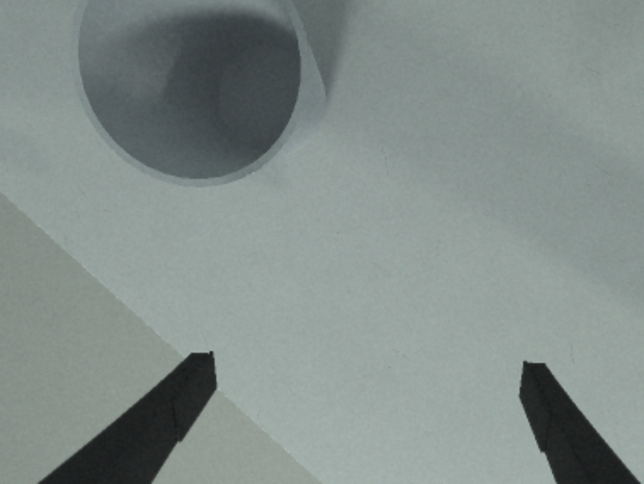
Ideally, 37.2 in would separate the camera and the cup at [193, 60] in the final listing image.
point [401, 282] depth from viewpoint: 10.5 in
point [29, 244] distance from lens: 44.5 in
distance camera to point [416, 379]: 10.8 in
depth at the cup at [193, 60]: 9.5 in
